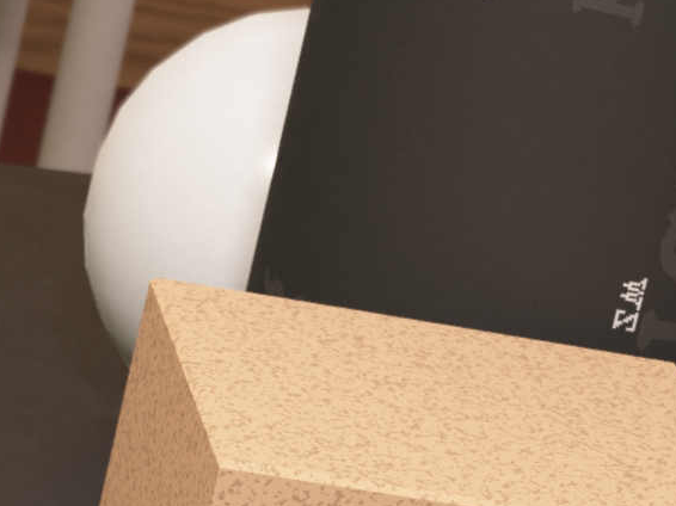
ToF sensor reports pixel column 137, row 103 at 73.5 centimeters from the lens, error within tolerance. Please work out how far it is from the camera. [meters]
0.735
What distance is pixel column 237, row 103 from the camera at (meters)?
0.72
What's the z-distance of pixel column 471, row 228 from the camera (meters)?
0.628
